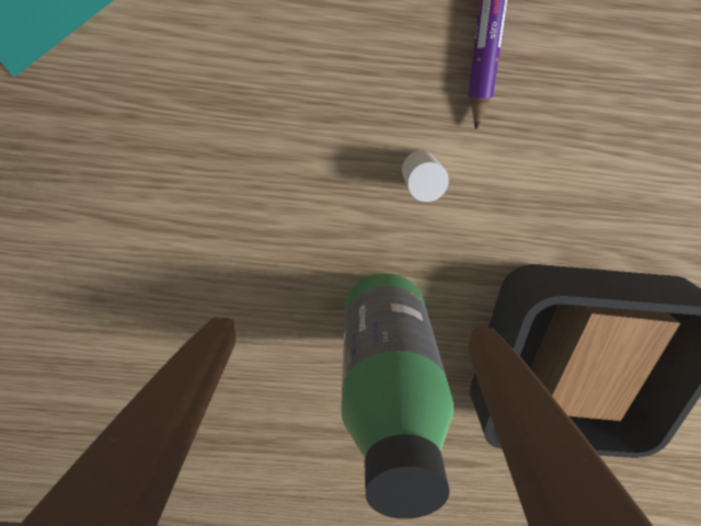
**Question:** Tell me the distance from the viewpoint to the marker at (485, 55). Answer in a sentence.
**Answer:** The camera sees the marker at (485, 55) at a depth of 17 cm.

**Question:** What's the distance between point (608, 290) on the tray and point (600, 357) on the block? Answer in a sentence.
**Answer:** Point (608, 290) on the tray and point (600, 357) on the block are 4 cm apart.

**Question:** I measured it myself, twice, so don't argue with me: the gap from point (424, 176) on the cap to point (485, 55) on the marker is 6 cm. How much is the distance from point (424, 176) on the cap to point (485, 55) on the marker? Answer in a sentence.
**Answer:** The vector from point (424, 176) on the cap to point (485, 55) on the marker has a length of 6 cm.

